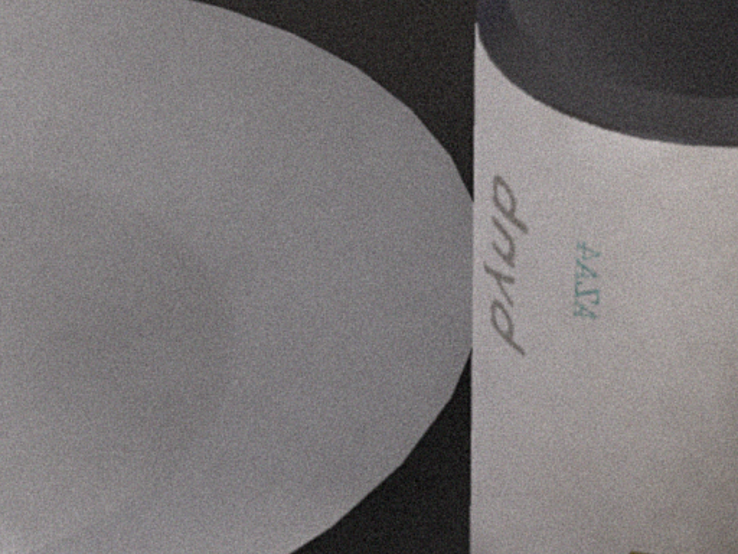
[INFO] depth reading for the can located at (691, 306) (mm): 337
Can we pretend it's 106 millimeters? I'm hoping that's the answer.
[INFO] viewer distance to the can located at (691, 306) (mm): 337
